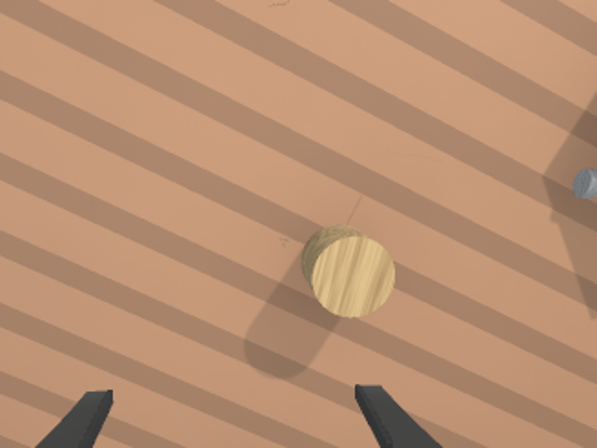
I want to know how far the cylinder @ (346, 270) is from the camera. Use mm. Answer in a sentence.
The distance between the lens and the cylinder @ (346, 270) is 188 mm.
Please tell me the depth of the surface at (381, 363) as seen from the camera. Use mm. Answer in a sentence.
In camera coordinates, the surface at (381, 363) has a depth of 225 mm.
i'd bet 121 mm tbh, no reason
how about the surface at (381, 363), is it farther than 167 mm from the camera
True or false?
true
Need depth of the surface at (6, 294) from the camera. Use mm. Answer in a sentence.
The range from the camera to the surface at (6, 294) is 197 mm.
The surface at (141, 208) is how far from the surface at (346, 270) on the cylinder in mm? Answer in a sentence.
The straight-line distance between the surface at (346, 270) on the cylinder and the surface at (141, 208) is 82 mm.
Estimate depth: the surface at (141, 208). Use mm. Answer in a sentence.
Seen from the camera, the surface at (141, 208) lies at a depth of 200 mm.
